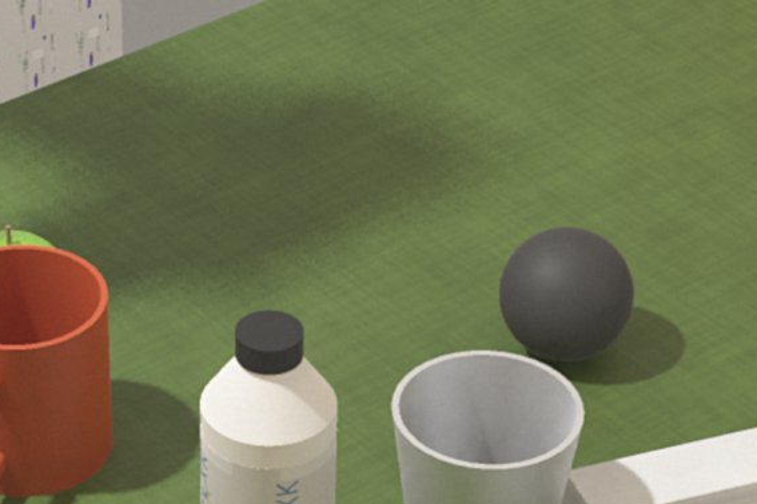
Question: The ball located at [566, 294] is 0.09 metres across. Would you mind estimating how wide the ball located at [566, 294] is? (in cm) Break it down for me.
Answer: Physical span = 9.0 cm (as stated)
Answer: 9.0 cm
